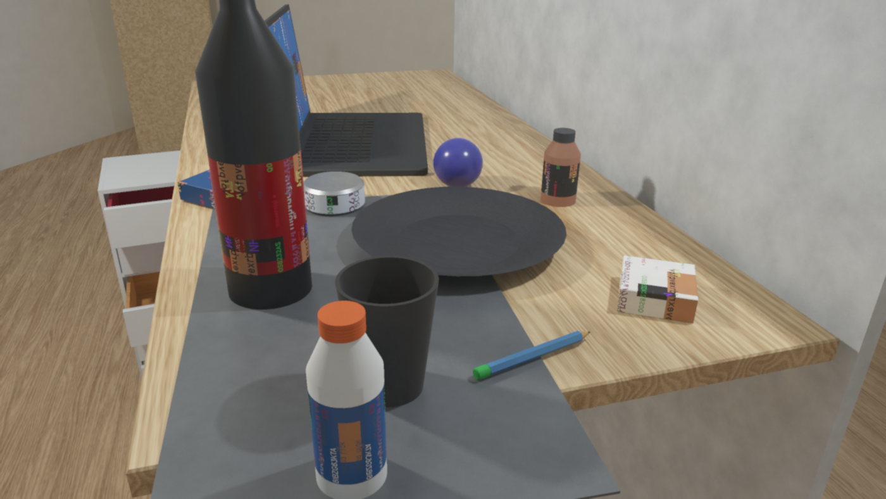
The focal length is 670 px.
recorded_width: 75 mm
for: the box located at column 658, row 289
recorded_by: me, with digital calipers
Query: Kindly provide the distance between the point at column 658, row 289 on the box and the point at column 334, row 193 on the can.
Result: 427 mm
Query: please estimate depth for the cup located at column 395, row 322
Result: 501 mm
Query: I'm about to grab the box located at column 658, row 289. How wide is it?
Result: 75 mm
